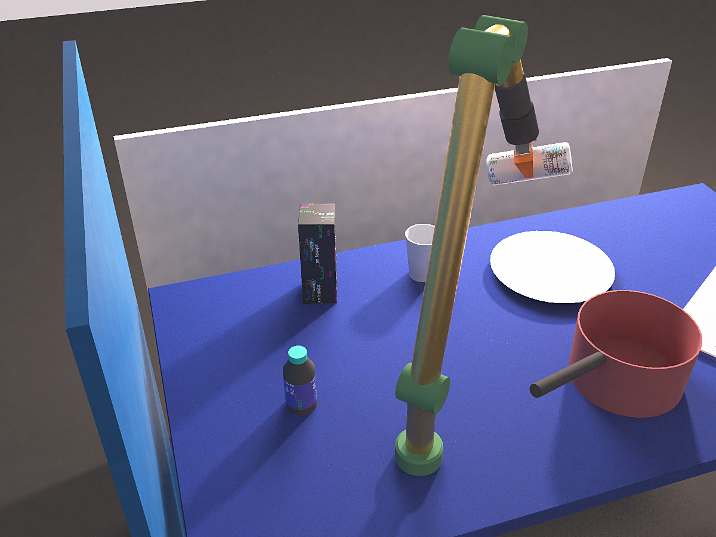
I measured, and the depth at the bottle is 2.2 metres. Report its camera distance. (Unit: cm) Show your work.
Distance from the camera ≈ 220.0 cm (your figure)
No estimate is needed, so the answer is 220.0 cm.
